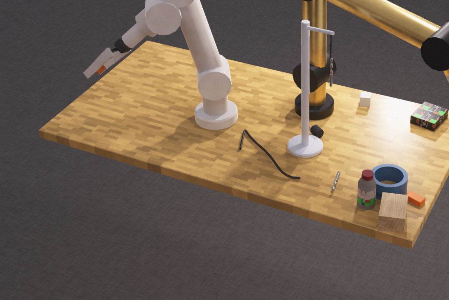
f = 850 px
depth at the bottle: 2.13 m
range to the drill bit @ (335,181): 2.26 m
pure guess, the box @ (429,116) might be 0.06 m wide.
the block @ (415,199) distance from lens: 2.17 m
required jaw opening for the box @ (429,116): 0.09 m
